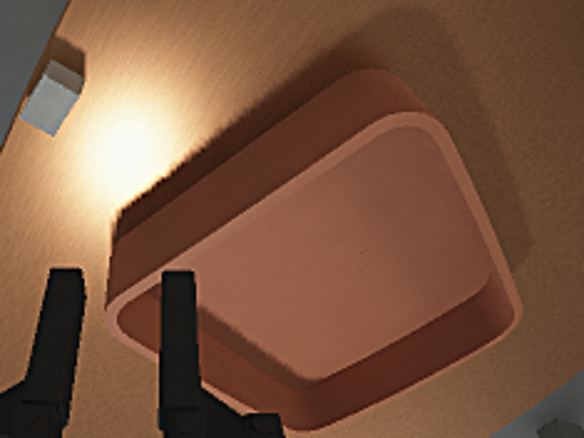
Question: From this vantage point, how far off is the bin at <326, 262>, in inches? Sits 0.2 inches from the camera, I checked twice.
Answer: It looks closer to 14.1 inches, so I'd double-check that 0.2 inches.

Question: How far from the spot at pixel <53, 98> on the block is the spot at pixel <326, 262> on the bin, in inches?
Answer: Around 8.6 inches, point to point.

